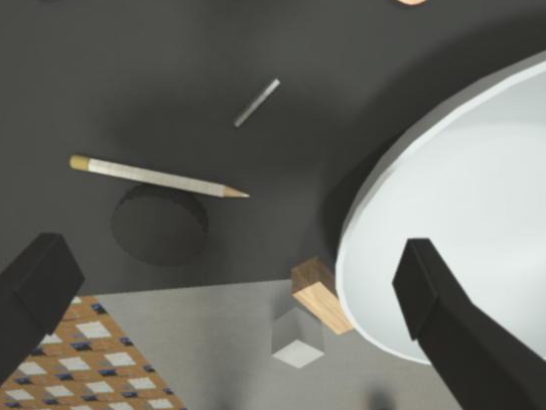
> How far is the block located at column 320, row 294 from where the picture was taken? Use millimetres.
Its depth is about 209mm.
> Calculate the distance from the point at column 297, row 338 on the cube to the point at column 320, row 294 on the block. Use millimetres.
Straight line: 47mm.
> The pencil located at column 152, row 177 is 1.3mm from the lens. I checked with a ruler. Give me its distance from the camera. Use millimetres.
Roughly 178mm. The 1.3mm figure must have the wrong number or unit.
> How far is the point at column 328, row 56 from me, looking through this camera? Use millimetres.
149mm, roughly.
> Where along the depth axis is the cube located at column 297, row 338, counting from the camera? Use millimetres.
It's about 233mm away.
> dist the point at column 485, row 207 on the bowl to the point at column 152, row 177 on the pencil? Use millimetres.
Roughly 191mm.
